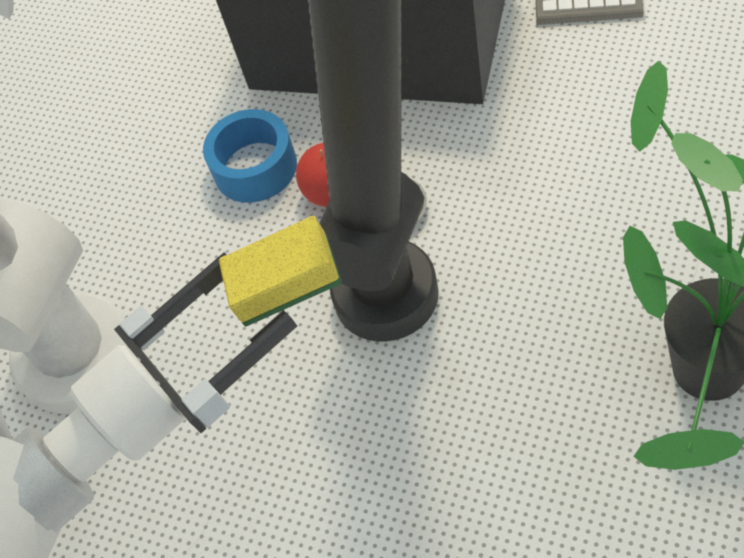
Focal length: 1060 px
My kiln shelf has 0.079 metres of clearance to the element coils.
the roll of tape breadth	0.099 metres
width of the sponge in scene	0.062 metres
